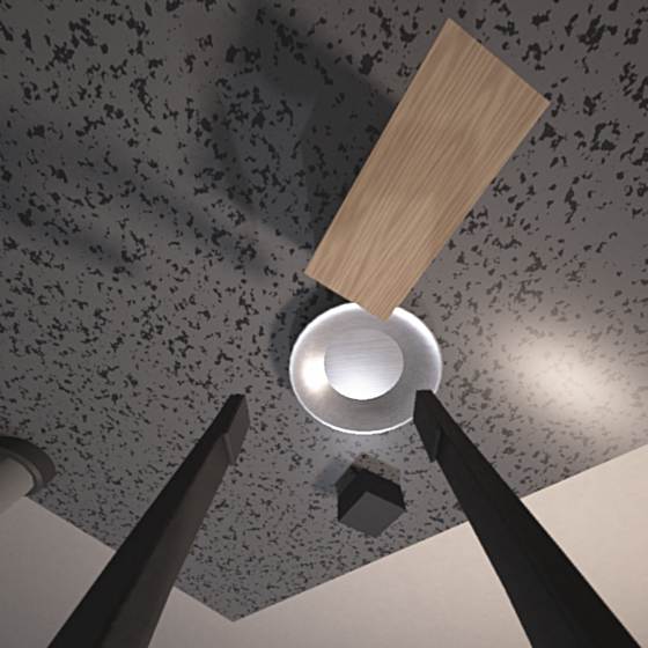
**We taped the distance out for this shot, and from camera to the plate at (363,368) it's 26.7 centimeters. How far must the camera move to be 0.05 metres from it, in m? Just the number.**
0.217

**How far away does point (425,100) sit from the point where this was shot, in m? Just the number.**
0.117

